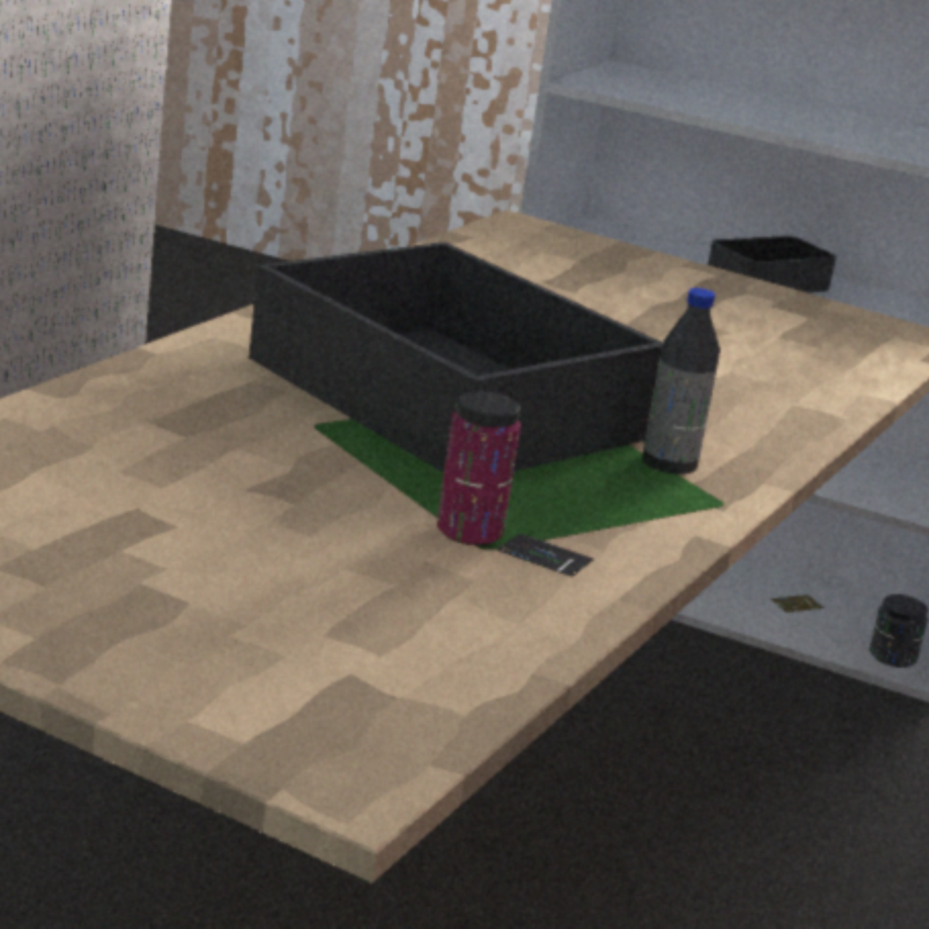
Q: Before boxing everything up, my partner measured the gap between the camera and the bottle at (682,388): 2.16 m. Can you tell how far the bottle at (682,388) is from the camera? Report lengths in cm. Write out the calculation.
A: Depth ~ 216.0 cm (your figure)
Answer: 216.0 cm
